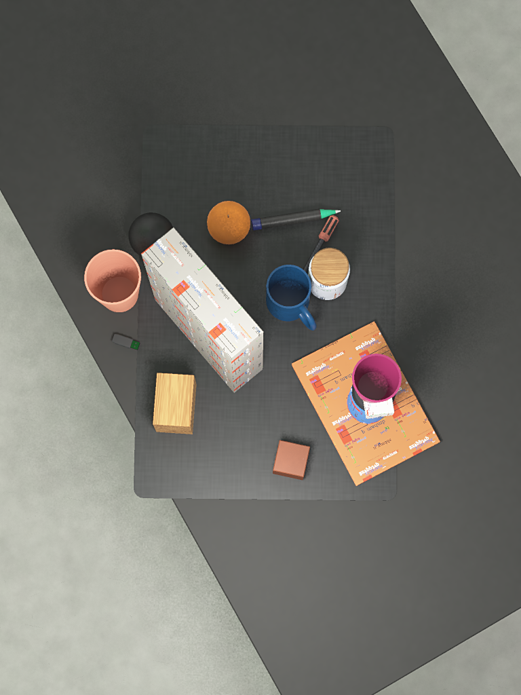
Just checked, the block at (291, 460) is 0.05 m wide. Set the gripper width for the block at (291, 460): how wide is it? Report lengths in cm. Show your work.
Actual size ≈ 5.0 cm (from the question)
No estimate is needed, so the answer is 5.0 cm.
